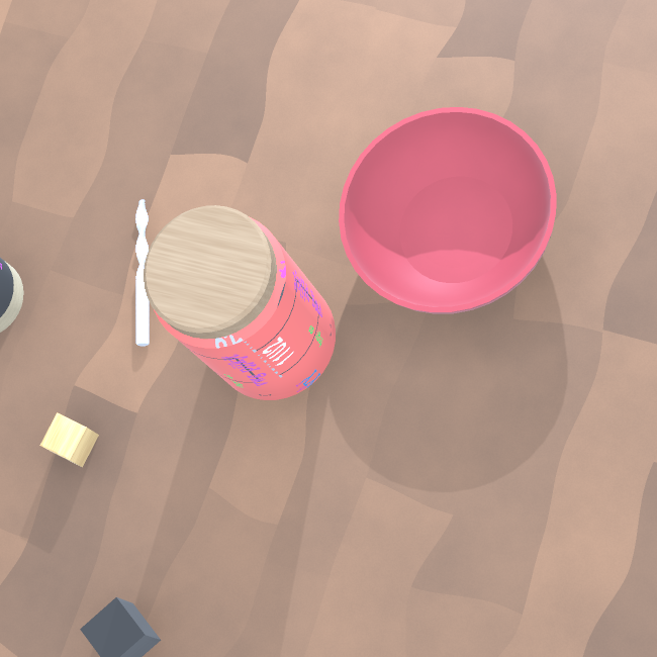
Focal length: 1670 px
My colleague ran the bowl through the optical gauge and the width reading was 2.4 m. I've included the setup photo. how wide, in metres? About 0.116 m, going by the photo. Is 2.4 m a typo?
